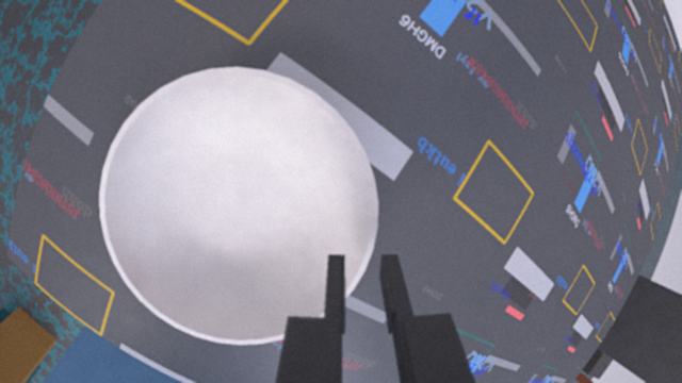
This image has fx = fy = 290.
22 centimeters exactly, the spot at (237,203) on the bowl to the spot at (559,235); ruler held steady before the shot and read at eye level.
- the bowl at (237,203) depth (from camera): 11.8 centimeters
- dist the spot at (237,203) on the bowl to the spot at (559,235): 22 centimeters
